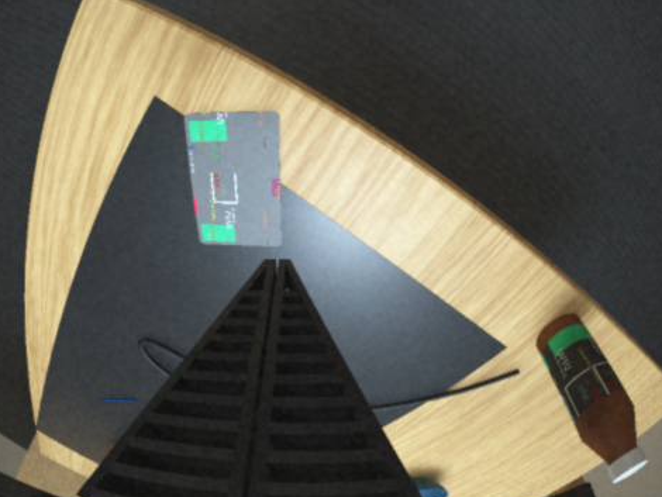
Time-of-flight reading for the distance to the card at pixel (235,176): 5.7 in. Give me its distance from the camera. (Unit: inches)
5.7
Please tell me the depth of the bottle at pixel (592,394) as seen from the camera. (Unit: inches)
6.1
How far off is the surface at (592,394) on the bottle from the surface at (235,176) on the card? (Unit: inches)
8.5
